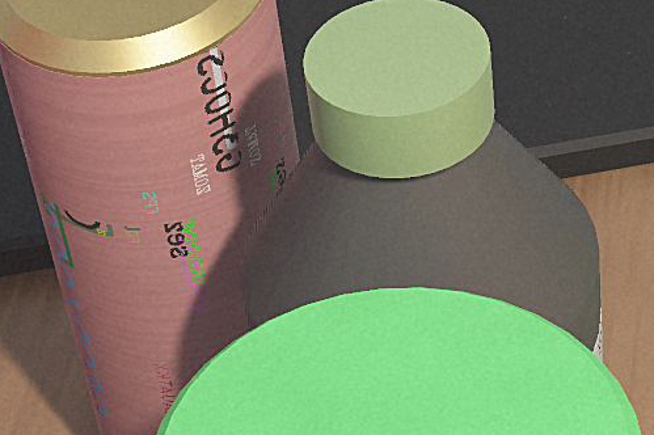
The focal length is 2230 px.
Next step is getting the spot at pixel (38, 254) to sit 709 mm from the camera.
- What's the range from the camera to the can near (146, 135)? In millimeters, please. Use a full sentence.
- The camera is separated from the can near (146, 135) by 404 mm.
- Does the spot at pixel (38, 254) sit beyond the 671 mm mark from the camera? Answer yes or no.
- No
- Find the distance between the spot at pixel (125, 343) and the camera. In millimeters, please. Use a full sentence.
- The spot at pixel (125, 343) is at a depth of 445 mm.
